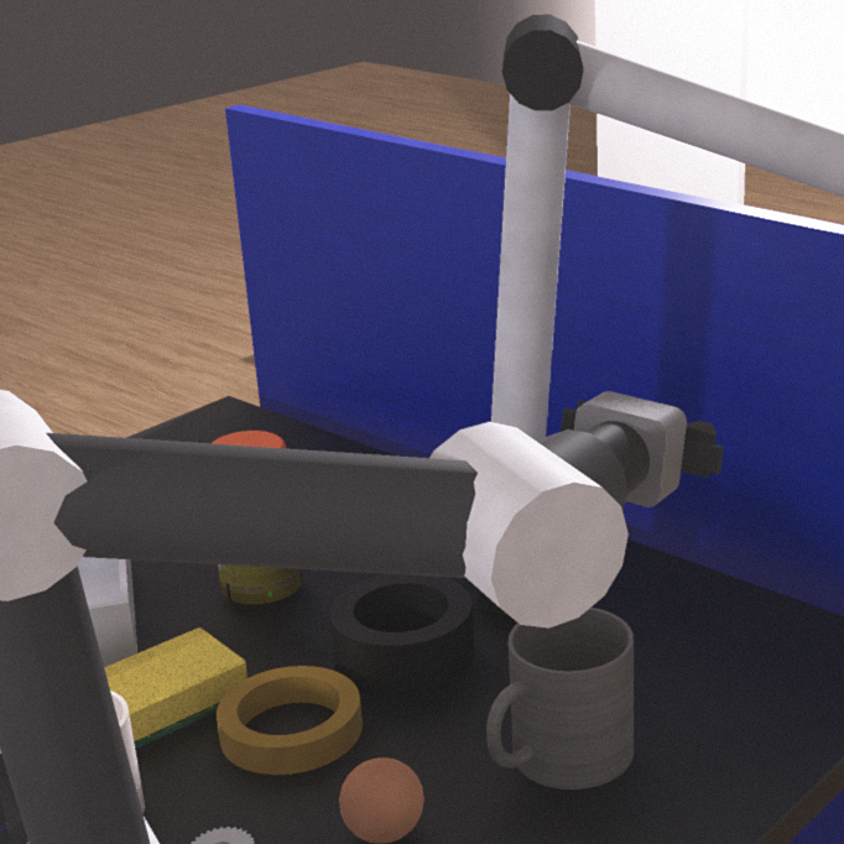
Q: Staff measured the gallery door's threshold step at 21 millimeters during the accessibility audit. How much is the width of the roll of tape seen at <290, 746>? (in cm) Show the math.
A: Distance ≈ 114.5 cm
Endpoints: (218, 730), (360, 710)
Size in the image = √((360 − 218)² + (730 − 710)²) = 143 px
Focal length ≈ 1550 px
True size = distance × size in the image ÷ focal length = 114.5 × 143 ÷ 1550 = 10.6 cm
